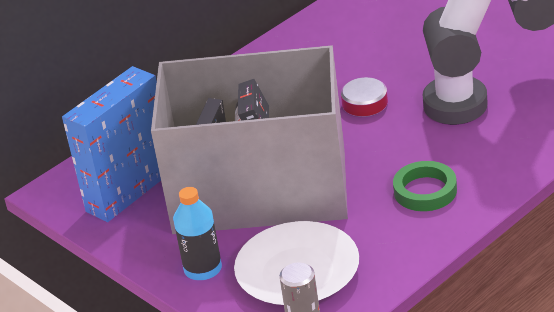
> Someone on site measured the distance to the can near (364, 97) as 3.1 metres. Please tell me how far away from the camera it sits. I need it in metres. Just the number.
3.1
